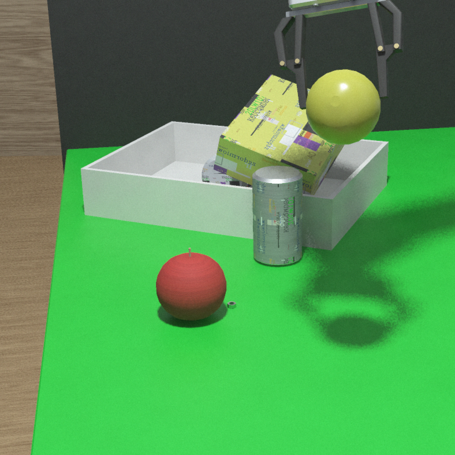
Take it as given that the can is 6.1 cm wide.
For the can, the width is 6.1 cm.
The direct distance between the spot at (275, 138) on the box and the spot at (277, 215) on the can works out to 15.4 cm.
